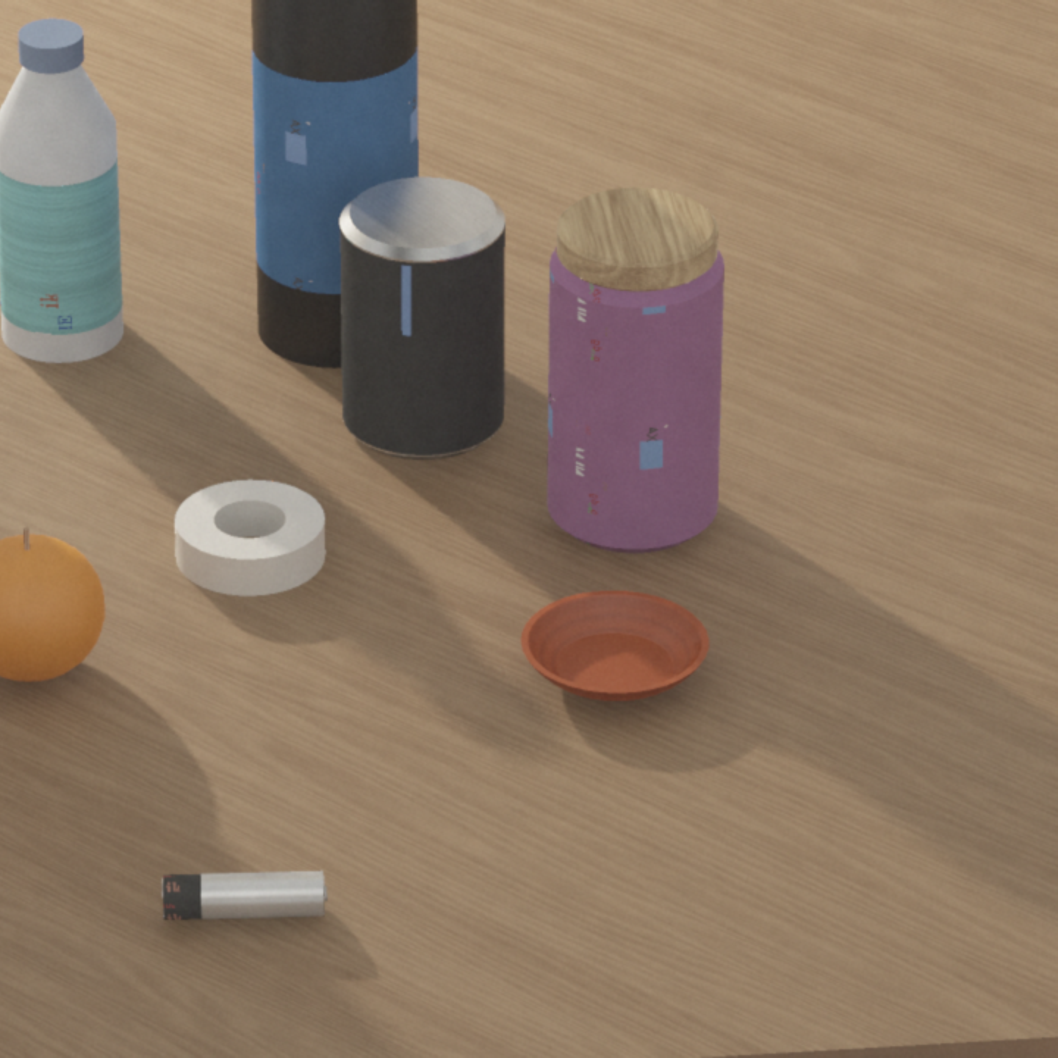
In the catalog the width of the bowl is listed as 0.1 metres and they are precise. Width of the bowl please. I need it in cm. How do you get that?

Real size = 10.0 cm (from the question)
So the width is 10.0 cm.
